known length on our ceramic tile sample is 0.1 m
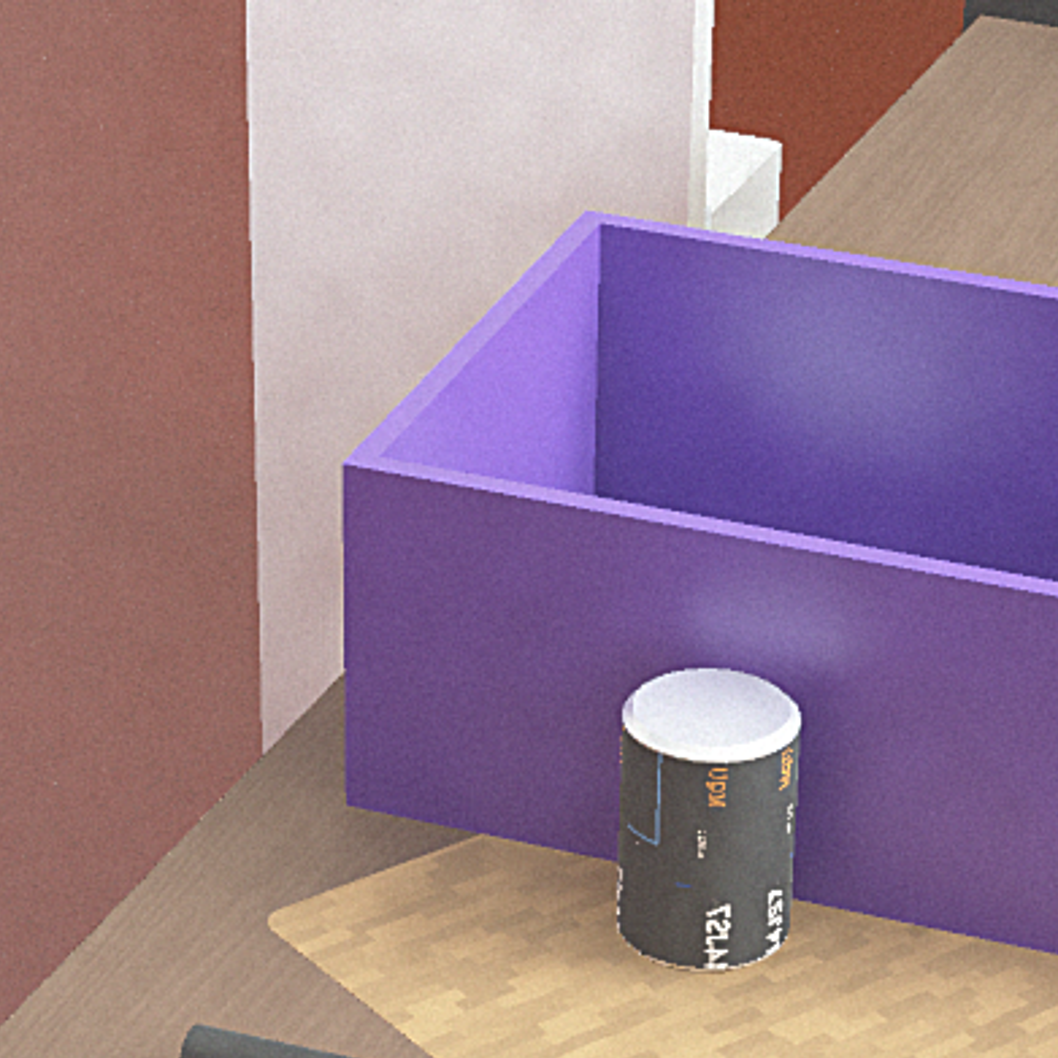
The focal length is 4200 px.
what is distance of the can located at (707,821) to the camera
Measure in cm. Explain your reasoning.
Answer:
Actual size ~ 12.7 cm
Opposite edges: (699, 972), (714, 670)
Apparent size = sqrt((714 - 699)**2 + (972 - 670)**2) = 302 px
Depth = focal length * actual size / apparent size = 4200 * 12.7 / 302 = 176.6 cm
